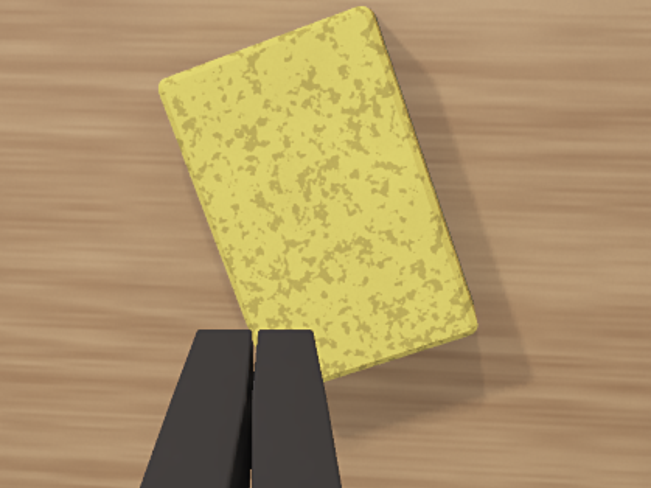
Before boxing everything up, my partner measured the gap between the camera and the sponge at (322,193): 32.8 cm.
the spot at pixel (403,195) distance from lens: 32.6 cm.
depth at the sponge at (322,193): 32.8 cm.
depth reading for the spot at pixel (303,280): 33.3 cm.
